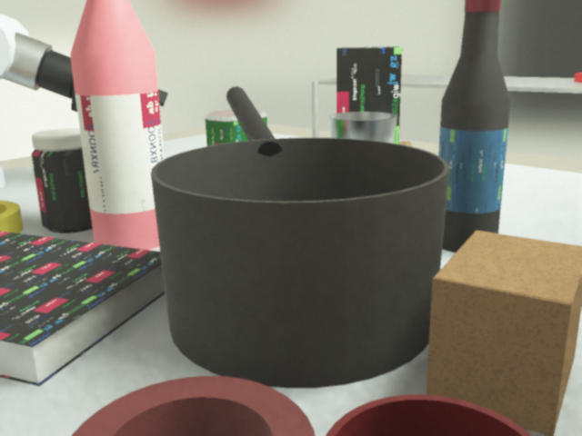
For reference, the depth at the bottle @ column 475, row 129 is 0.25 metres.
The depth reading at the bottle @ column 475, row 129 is 0.25 metres.
